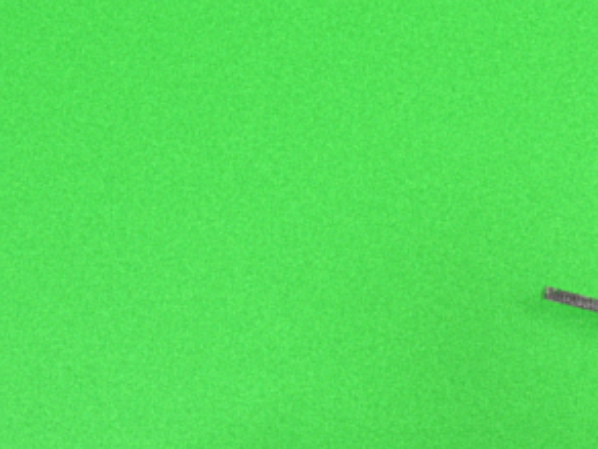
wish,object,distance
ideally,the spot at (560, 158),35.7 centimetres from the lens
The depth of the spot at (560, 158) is 26 centimetres.
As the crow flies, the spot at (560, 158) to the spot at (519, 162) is 1.7 centimetres.
